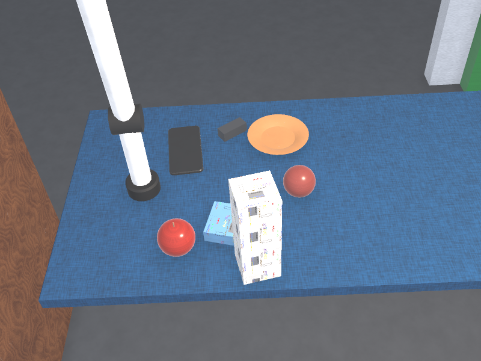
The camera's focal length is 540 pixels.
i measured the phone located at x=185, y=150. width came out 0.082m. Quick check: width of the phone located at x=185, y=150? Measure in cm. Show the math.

Actual size = 8.2 cm, as given
Answer: 8.2 cm
